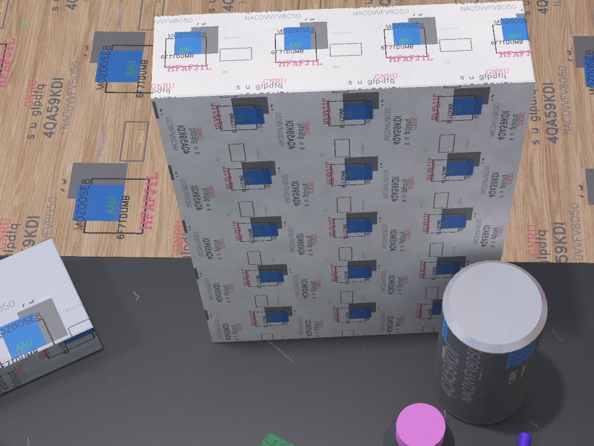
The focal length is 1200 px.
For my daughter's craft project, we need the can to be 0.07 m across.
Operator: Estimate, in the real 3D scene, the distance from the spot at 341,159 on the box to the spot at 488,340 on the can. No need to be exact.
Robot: 0.15 m.
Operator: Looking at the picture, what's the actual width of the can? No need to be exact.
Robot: 0.06 m.
